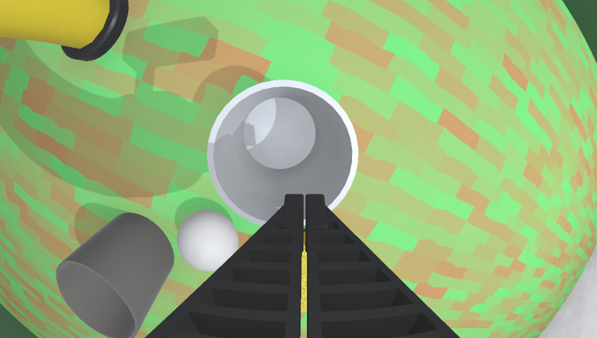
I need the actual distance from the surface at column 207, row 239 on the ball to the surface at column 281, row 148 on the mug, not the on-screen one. 10 cm
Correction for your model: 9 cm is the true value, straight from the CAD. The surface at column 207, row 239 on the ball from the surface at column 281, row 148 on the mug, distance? 9 cm
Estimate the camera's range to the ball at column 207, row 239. 16.7 cm
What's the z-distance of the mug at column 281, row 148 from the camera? 20 cm
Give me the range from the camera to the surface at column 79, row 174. 19 cm
